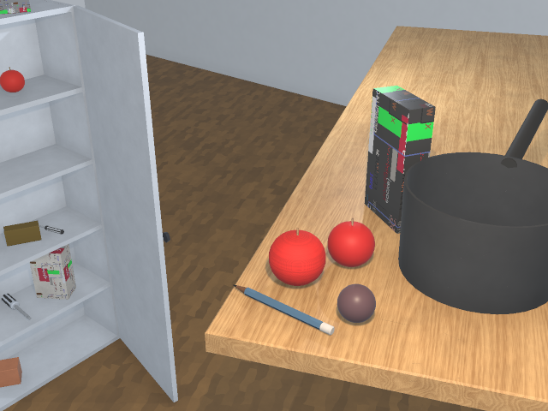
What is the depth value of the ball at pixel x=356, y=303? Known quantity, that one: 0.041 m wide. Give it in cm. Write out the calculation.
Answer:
Actual size = 4.1 cm, as given
Opposite edges: (337, 303), (375, 303)
Apparent size = 375 - 337 = 38 px
Focal length ≈ 650 px
Depth = focal length × actual size / apparent size = 650 × 4.1 / 38 = 70.1 cm
